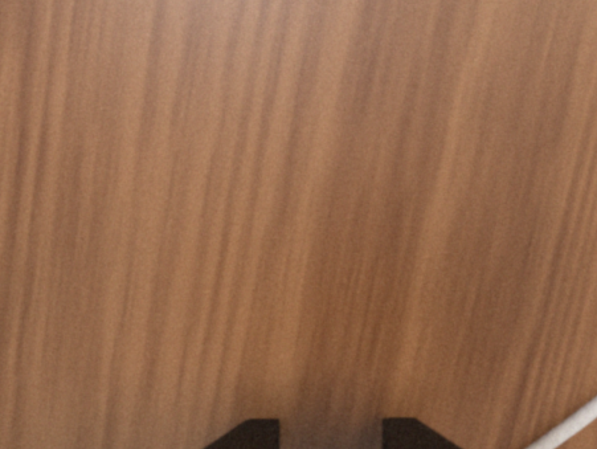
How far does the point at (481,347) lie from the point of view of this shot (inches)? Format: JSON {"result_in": 6.4}
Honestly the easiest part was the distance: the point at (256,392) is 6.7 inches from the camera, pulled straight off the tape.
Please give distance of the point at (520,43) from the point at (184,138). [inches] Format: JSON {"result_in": 3}
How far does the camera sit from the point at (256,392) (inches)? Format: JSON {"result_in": 6.7}
